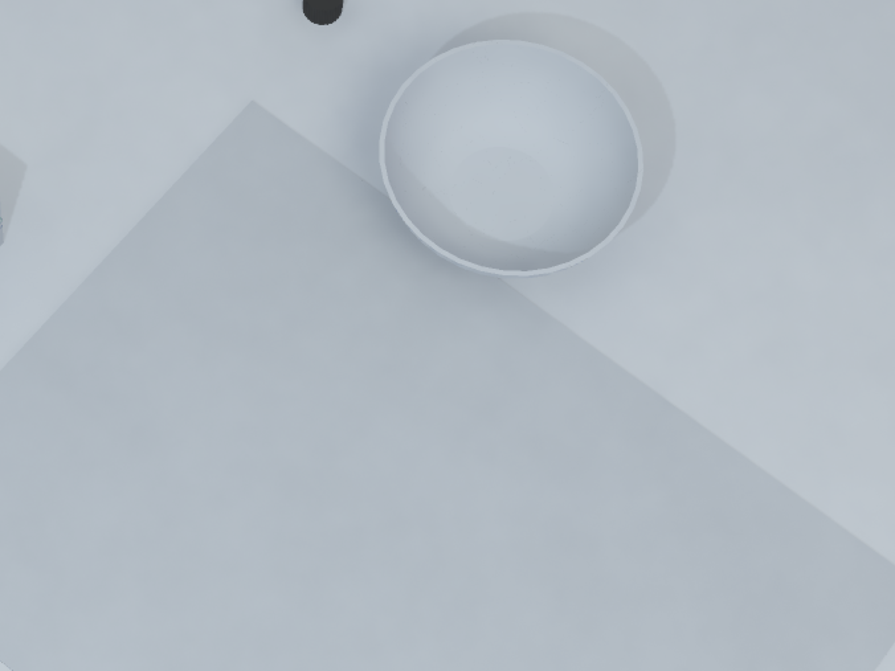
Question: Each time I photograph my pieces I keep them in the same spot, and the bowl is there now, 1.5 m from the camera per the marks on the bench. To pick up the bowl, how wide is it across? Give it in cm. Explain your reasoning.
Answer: Distance = 150.0 cm, as given
Edge pixels: (380, 159), (642, 159)
Size in the image = 642 - 380 = 262 px
Focal length ~ 2910 px
Actual size = distance * size in the image / focal length = 150.0 * 262 / 2910 = 13.5 cm
